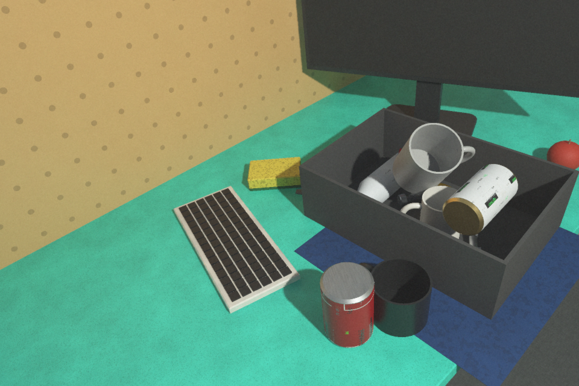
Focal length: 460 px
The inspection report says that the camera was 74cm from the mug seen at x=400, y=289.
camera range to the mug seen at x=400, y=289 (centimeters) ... 74
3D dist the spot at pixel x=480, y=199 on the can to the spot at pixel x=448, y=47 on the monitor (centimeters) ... 43
